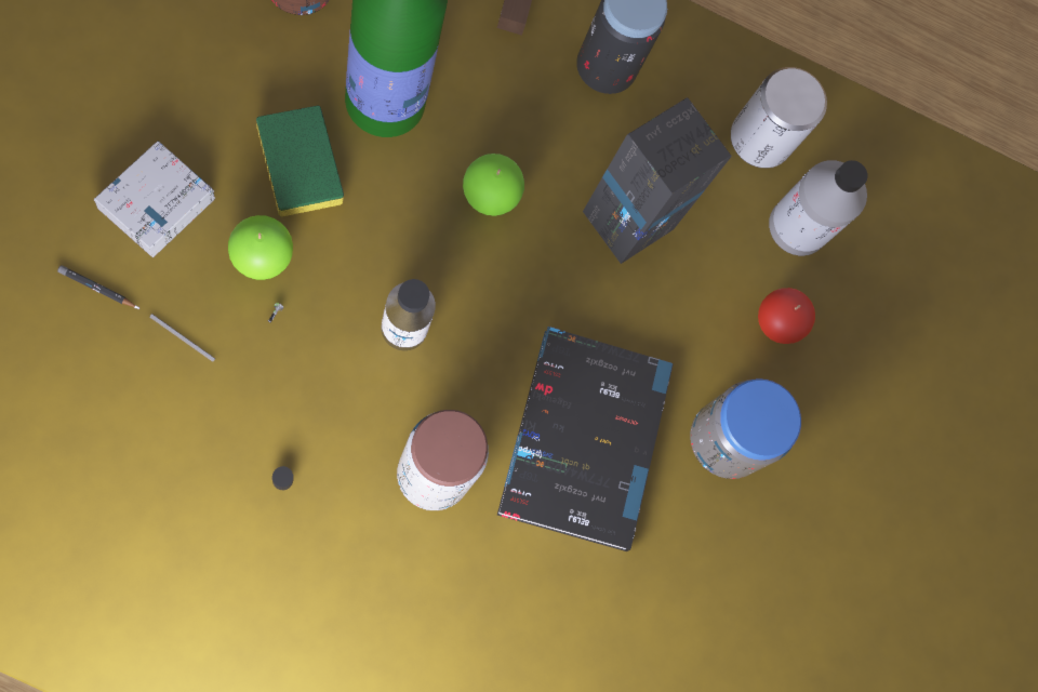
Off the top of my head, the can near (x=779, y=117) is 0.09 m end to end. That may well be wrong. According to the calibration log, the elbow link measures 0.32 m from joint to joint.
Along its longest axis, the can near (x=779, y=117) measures 0.12 m.
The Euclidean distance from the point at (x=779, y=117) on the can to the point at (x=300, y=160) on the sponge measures 0.51 m.
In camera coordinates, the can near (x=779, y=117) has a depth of 1.39 m.
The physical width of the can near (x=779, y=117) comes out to 0.07 m.
